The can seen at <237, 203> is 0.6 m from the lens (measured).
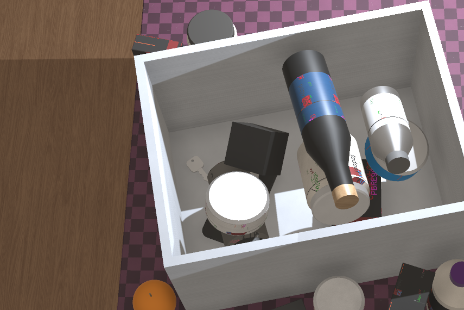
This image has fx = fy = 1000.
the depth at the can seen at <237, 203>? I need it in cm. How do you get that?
Distance from the camera ≈ 60.0 cm (given)
No estimate is needed, so the answer is 60.0 cm.
